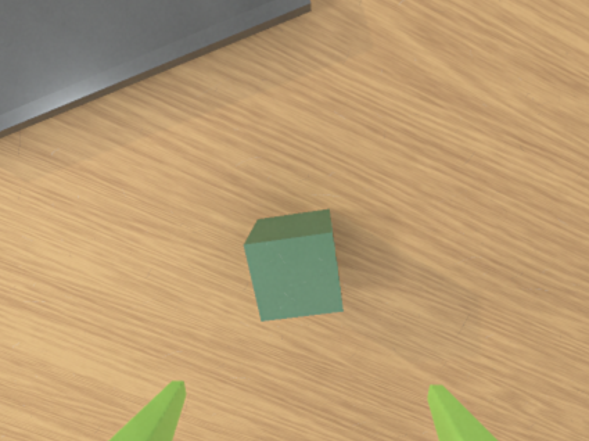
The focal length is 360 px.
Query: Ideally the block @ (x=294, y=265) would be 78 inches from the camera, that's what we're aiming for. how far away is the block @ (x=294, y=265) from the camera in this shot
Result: The block @ (x=294, y=265) sits about 8.2 inches away.
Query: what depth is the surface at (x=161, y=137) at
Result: The depth is 9.6 inches.
